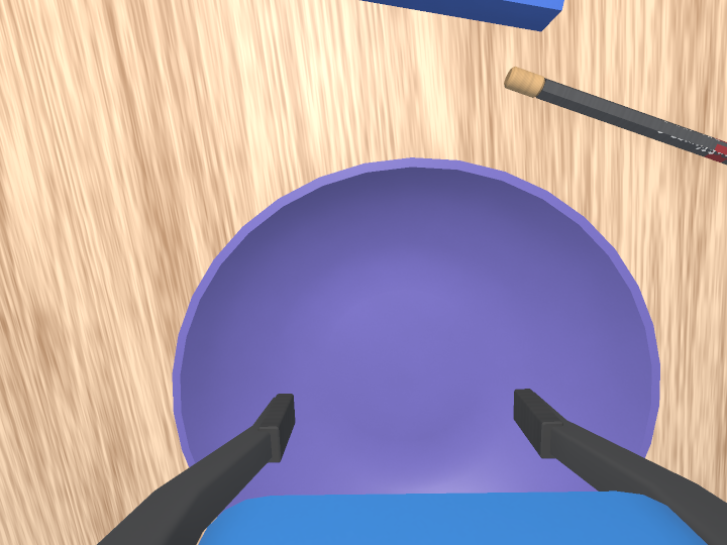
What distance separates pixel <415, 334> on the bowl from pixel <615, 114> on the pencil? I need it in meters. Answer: Approx. 0.121 m
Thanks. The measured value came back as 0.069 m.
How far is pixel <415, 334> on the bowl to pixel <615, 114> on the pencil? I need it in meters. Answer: 0.069 m
